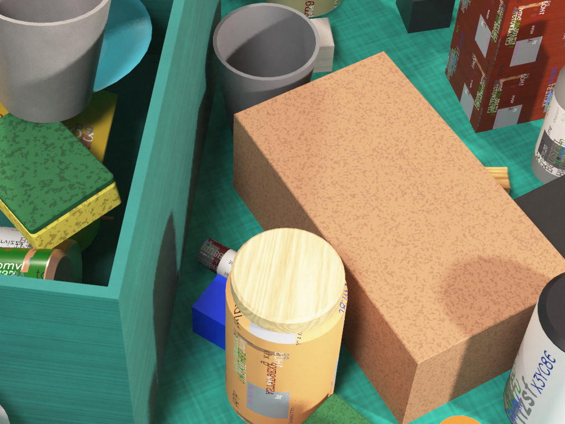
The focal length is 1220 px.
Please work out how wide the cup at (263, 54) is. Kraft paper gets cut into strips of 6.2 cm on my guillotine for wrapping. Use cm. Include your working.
Distance from the camera ~ 91.8 cm
Edges: (220, 81), (309, 20)
Span in pixels = sqrt((309 - 220)**2 + (81 - 20)**2) = 108 px
Real span = distance from the camera * span in pixels / focal length = 91.8 * 108 / 1220 = 8.1 cm
